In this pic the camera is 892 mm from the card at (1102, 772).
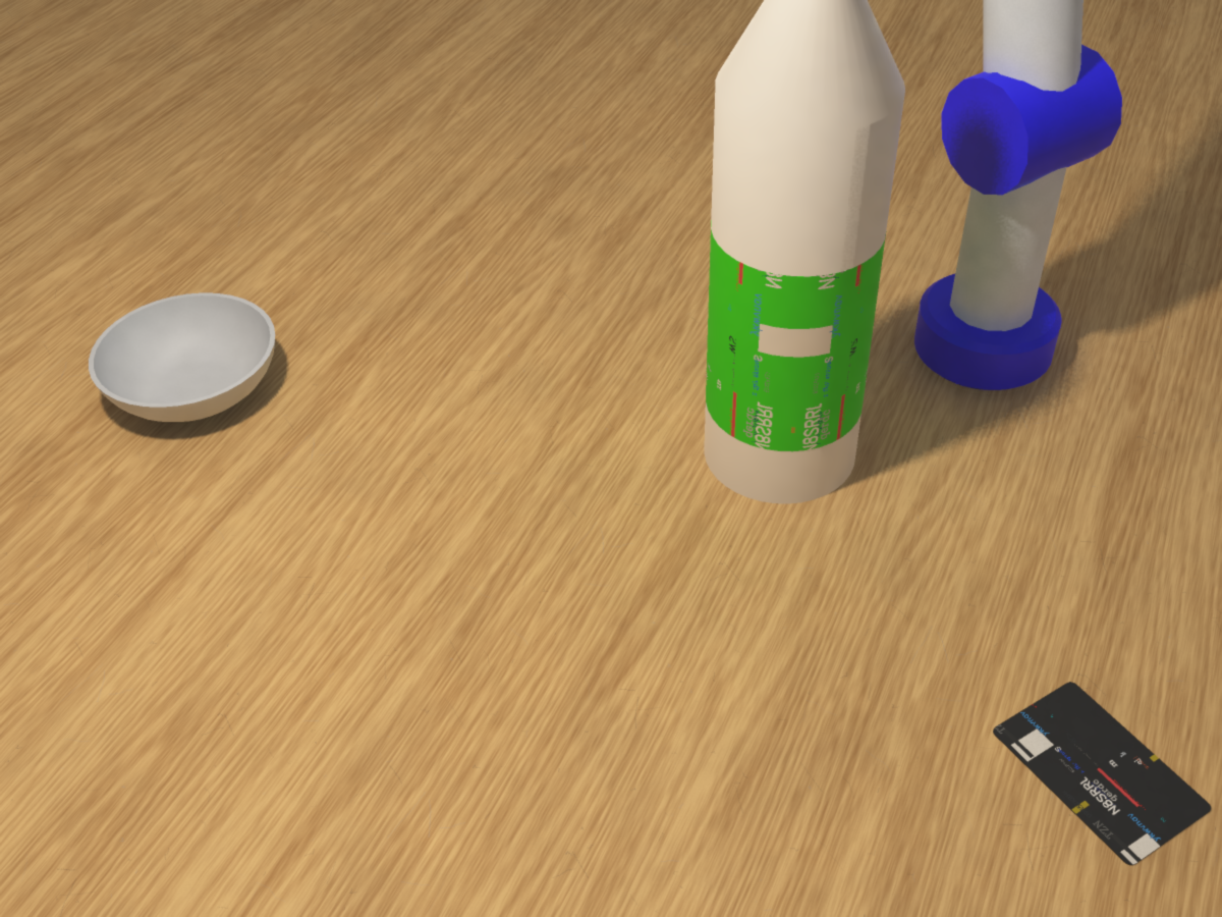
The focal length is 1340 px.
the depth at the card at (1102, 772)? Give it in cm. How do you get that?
Depth = 89.2 cm (given)
No estimate is needed, so the answer is 89.2 cm.
